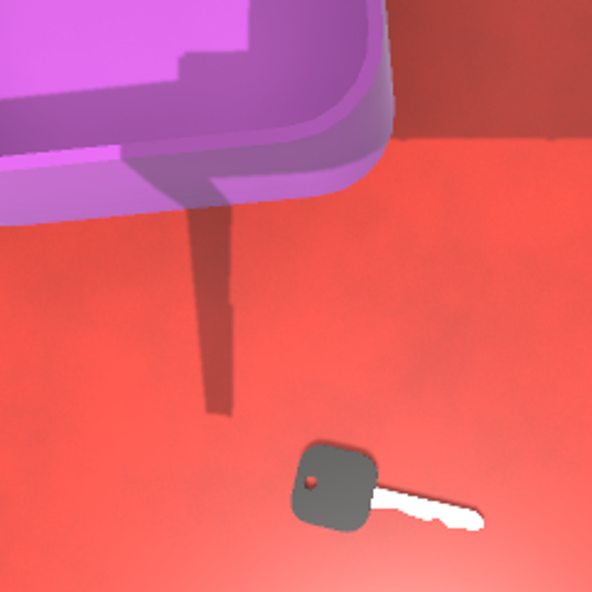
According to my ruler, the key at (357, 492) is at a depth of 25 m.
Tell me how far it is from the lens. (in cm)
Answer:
Roughly 24.9 cm. The 25 m figure must have the wrong number or unit.
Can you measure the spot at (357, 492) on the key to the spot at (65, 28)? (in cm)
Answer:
about 16.7 cm
